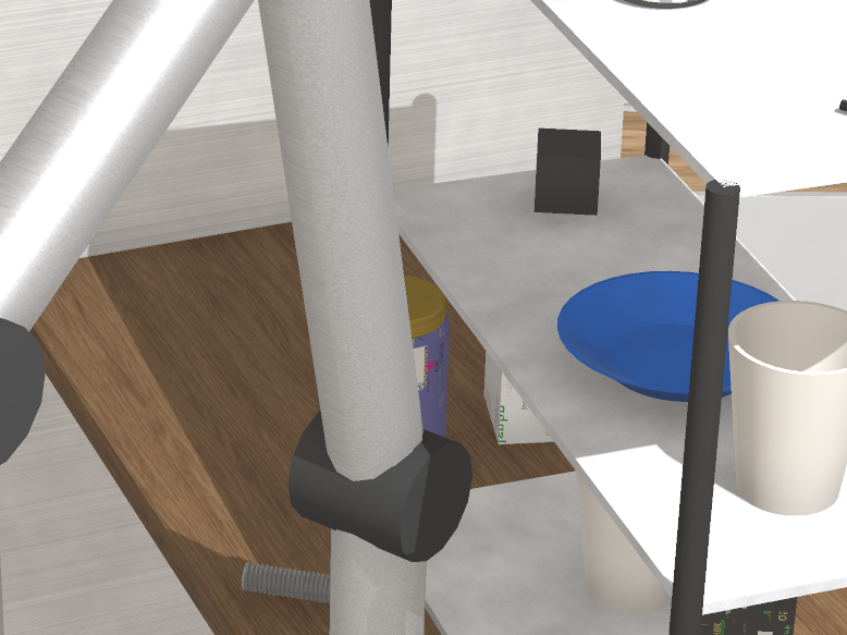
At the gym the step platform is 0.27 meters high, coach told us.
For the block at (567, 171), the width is 0.04 meters.
